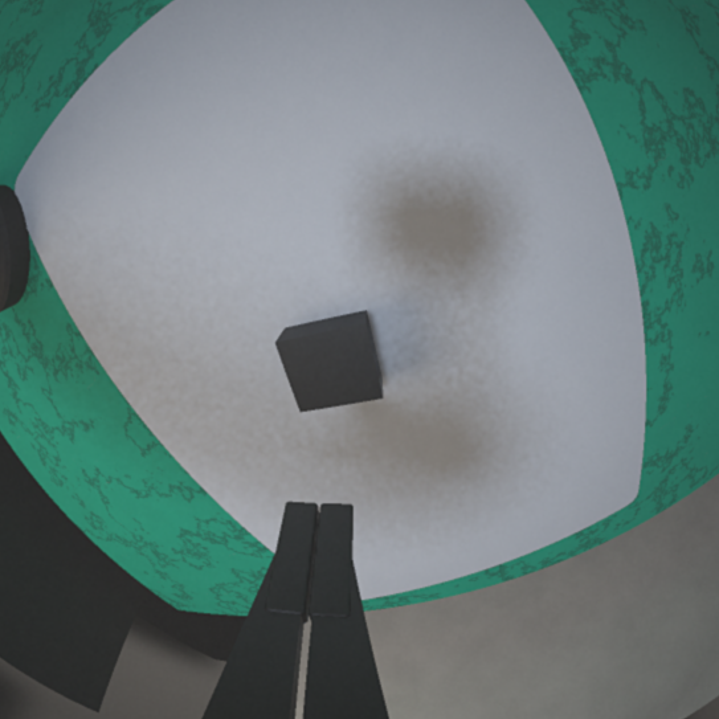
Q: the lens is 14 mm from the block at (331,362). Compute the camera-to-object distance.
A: About 14 centimeters, going by the photo. Is 14 mm a typo?
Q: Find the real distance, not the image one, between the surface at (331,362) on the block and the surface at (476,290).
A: approximately 7 centimeters
